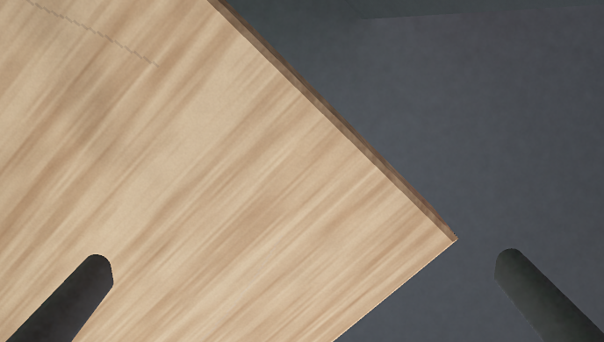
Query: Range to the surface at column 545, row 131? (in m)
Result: 0.876 metres.
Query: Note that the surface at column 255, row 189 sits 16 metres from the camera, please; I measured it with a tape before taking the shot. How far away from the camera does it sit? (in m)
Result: About 0.127 metres, going by the photo. Is 16 metres a typo?
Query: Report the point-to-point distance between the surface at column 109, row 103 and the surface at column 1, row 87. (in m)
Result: 0.03 metres.
